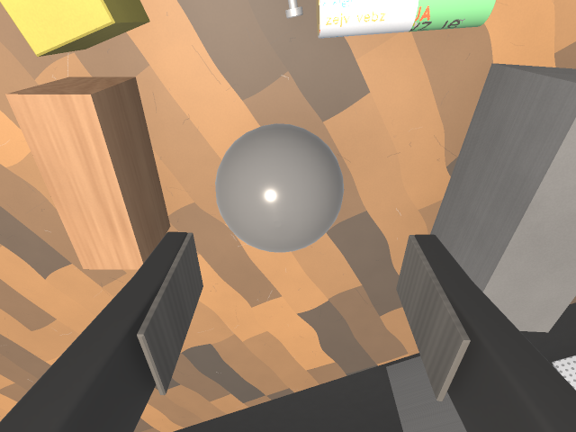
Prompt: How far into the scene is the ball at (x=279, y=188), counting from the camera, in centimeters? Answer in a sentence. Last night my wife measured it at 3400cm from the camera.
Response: I think there's been a mix-up: it looks like 12.8cm, not 3400cm.

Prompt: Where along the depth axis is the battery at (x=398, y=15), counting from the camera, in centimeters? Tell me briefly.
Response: 13cm.

